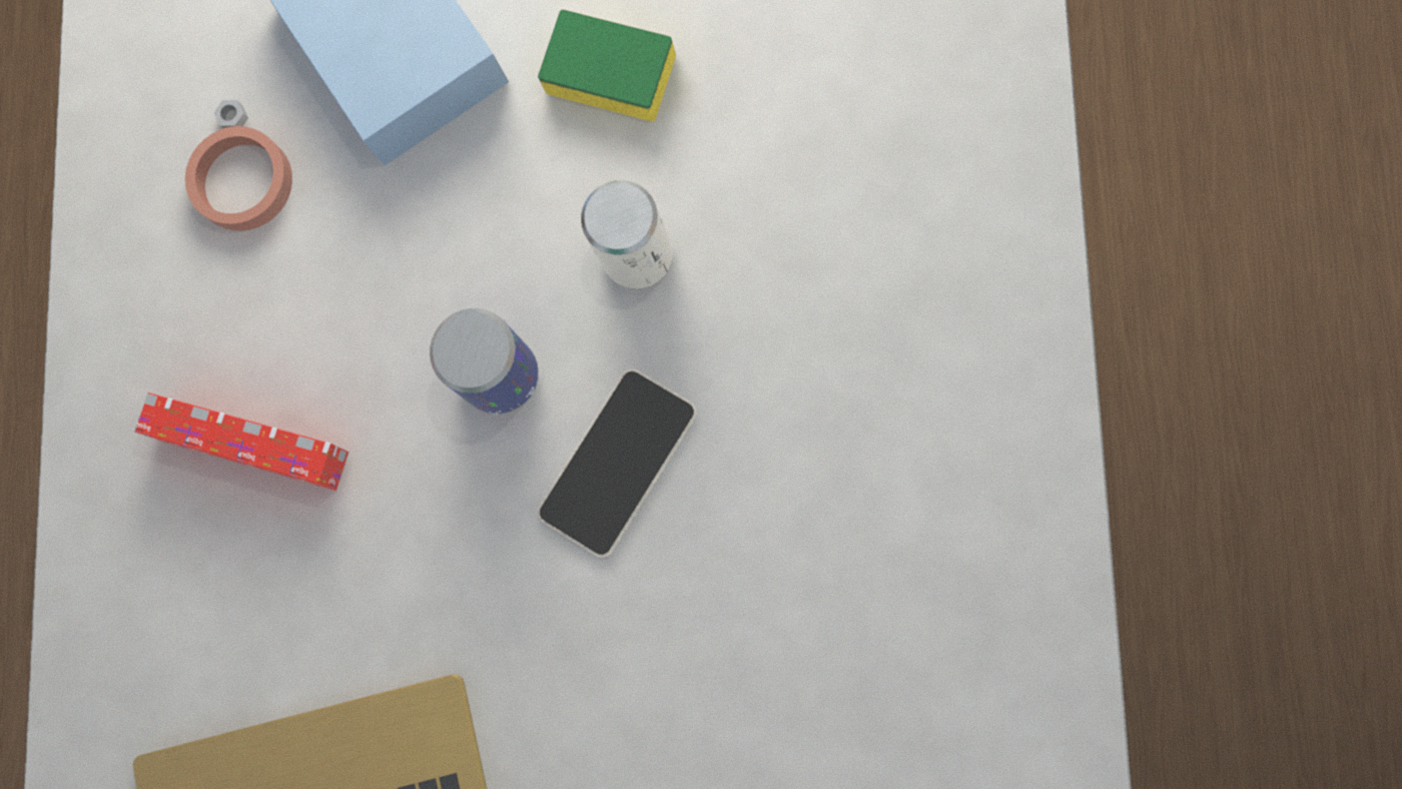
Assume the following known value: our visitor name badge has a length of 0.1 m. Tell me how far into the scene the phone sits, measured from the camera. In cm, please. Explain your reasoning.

Physical span ≈ 16.1 cm
Endpoints: (569, 539), (664, 386)
Span in the image = √((664 - 569)² + (539 - 386)²) = 180 px
Focal length ≈ 1560 px
Distance = focal length × physical span / span in the image = 1560 × 16.1 / 180 = 139.5 cm
